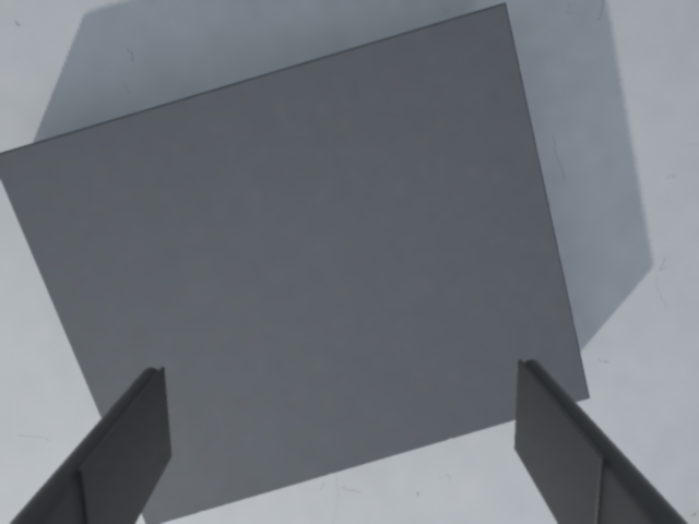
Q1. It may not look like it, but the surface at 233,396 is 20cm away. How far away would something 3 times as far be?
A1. That comes to 60cm.

